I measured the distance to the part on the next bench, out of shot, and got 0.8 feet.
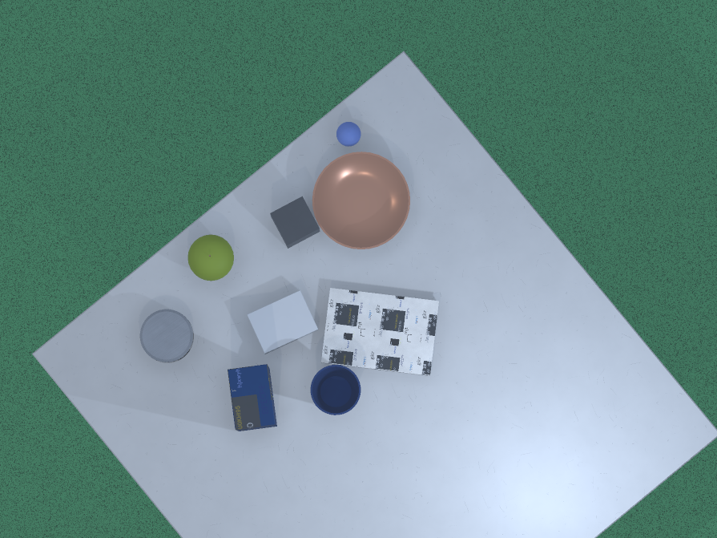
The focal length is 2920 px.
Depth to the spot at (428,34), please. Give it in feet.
17.6

